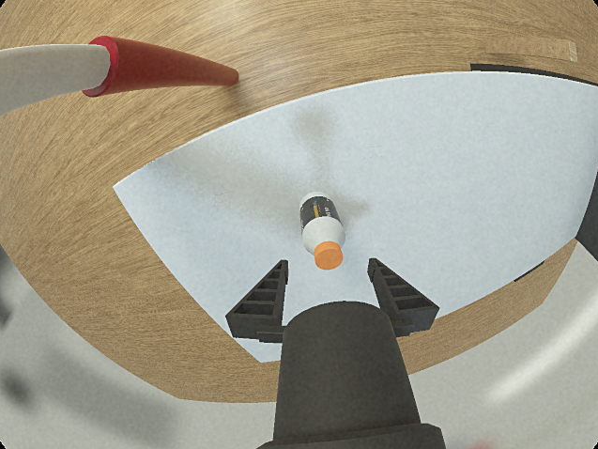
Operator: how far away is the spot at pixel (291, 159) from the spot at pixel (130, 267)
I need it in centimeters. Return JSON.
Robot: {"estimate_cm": 185}
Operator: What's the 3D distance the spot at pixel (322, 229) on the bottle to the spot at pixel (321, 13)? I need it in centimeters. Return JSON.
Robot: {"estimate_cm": 107.1}
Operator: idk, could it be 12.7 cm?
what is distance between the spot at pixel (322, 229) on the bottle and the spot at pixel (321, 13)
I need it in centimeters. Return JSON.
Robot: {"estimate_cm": 107.1}
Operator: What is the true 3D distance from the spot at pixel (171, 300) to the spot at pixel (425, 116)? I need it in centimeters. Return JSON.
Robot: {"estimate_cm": 208.6}
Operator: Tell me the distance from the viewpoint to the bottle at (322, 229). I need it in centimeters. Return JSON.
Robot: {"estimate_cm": 24.9}
